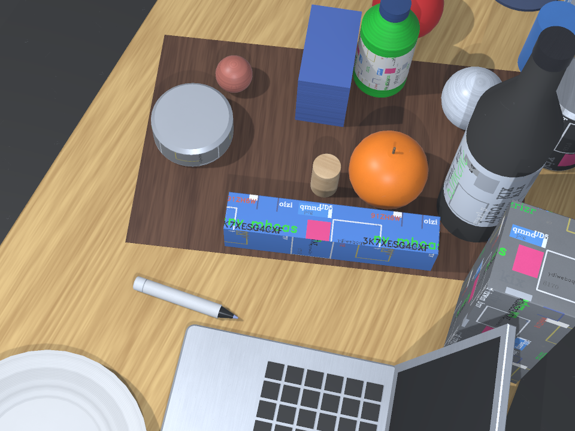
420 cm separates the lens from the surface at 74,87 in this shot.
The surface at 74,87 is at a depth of 420 cm.
